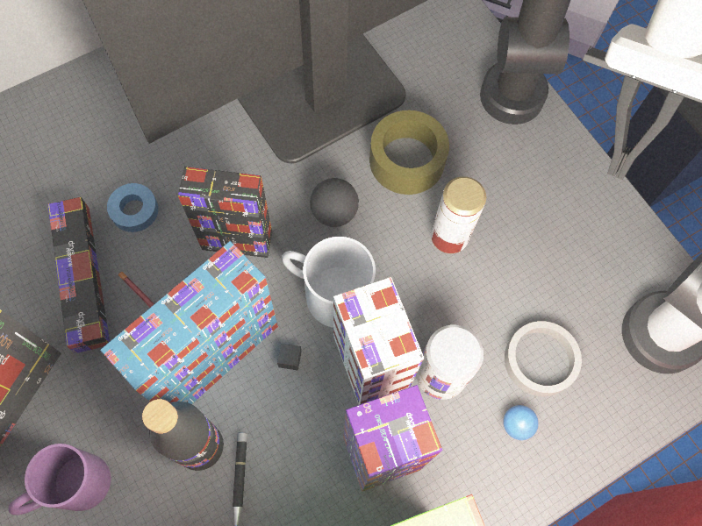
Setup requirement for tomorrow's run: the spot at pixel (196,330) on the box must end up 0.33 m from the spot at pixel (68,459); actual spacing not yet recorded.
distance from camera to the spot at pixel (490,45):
1.147 m
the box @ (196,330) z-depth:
0.771 m
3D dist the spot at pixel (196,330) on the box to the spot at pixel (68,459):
0.282 m
